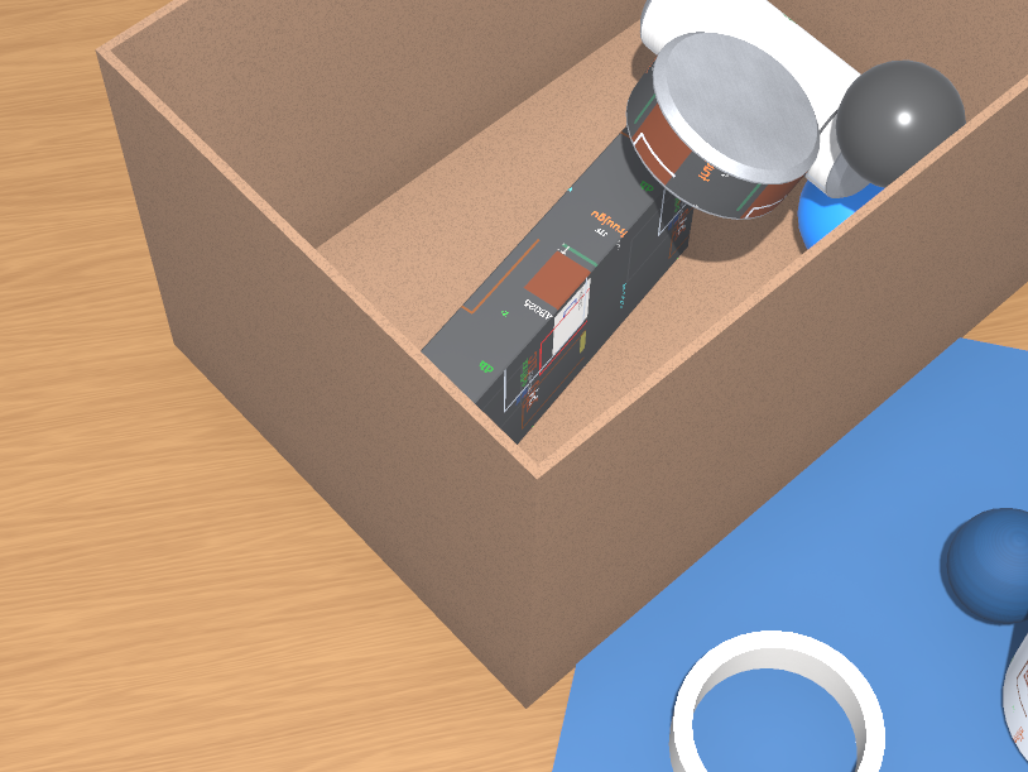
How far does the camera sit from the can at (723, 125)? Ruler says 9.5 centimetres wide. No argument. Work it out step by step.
True size = 9.5 cm, as given
Opposite edges: (649, 66), (795, 183)
Apparent size = sqrt((795 - 649)**2 + (183 - 66)**2) = 187 px
Focal length ~ 1930 px
Distance from the camera = focal length * true size / apparent size = 1930 * 9.5 / 187 = 98.0 cm
